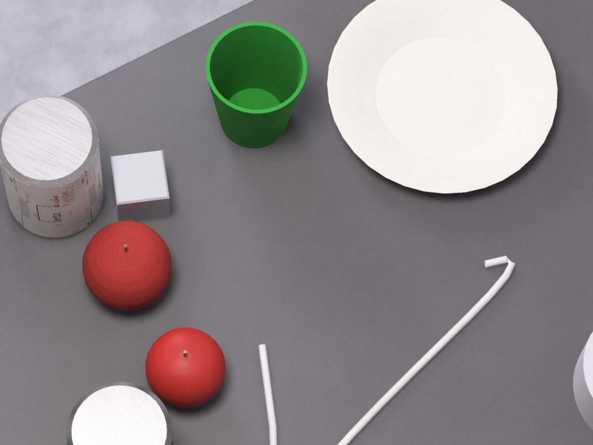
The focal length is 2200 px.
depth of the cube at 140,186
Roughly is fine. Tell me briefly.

The depth of the cube at 140,186 is 5 ft.

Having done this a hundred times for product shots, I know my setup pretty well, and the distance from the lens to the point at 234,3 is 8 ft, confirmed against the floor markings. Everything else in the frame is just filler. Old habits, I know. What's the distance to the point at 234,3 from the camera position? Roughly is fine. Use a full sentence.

The z-distance from the camera to the point at 234,3 is 8 ft.

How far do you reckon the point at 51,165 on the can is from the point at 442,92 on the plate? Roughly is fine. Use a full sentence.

The point at 51,165 on the can and the point at 442,92 on the plate are 1 ft apart.

